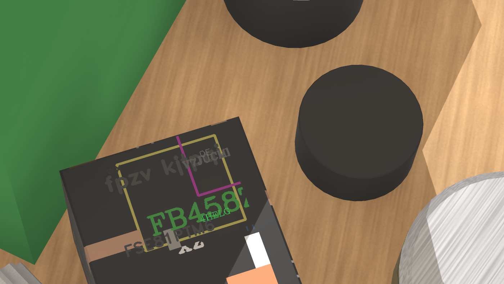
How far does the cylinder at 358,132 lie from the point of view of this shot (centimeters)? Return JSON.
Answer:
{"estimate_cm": 57.6}
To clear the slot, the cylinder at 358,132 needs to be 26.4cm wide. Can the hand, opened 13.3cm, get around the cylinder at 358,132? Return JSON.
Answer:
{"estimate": true}
